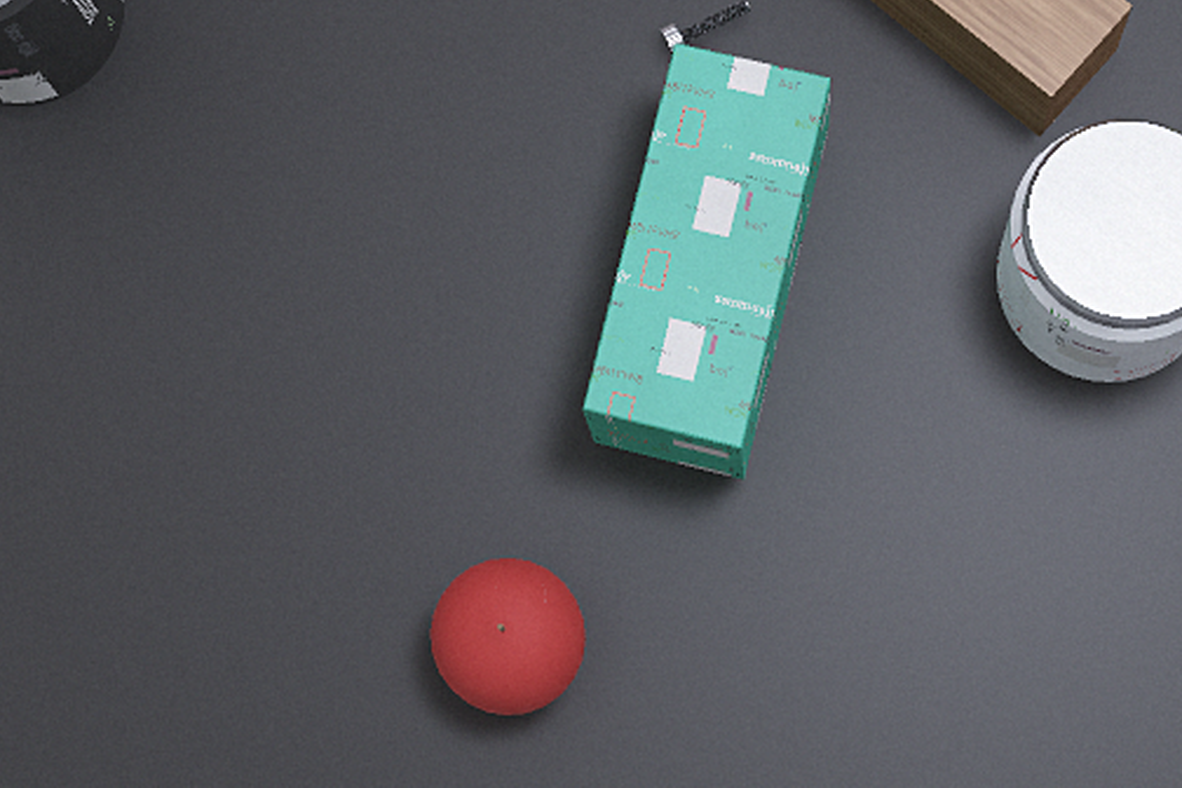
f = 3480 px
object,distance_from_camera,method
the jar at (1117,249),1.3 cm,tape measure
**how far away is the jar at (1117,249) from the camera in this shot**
1.3 cm can't be right. It looks like about 1.34 meters.

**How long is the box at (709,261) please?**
0.17 meters

